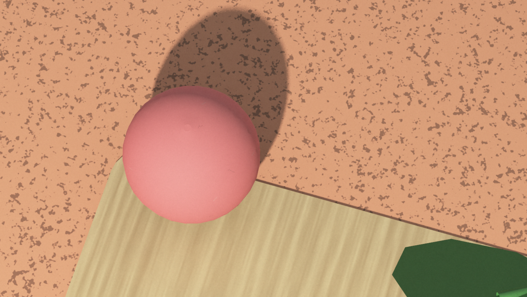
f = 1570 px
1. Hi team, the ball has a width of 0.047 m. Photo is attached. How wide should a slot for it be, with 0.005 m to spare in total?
0.052 m
